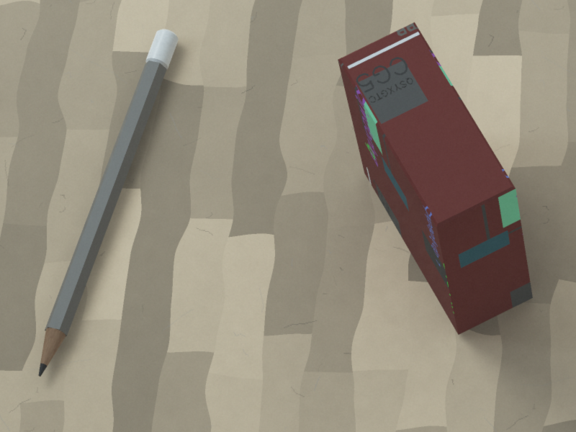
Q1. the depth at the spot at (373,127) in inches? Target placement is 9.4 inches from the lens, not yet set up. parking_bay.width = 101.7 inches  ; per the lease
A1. 43.9

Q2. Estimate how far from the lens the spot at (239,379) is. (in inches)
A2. 45.6

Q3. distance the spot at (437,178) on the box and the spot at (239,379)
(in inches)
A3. 4.5

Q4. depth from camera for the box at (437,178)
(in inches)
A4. 43

